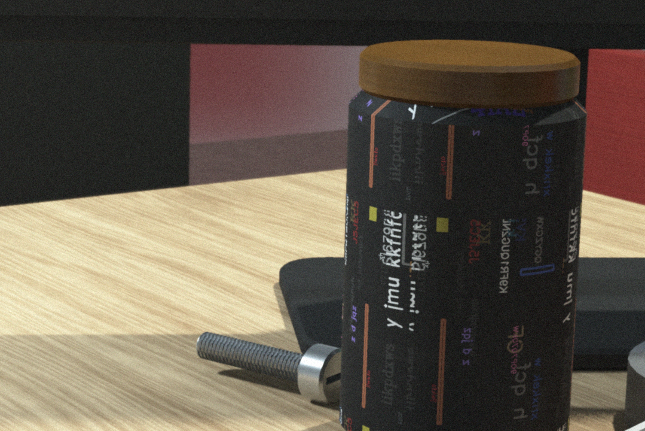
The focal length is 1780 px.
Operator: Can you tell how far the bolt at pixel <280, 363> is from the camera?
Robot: Approx. 72.2 cm.
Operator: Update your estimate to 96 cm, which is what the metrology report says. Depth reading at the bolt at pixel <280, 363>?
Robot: 96 cm.
